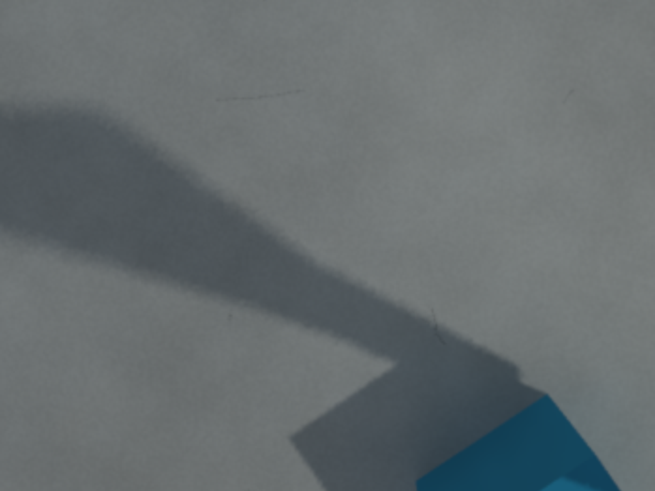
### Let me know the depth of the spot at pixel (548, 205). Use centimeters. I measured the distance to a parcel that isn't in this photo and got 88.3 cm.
16.3 cm

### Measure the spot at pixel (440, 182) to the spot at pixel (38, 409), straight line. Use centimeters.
9.1 cm

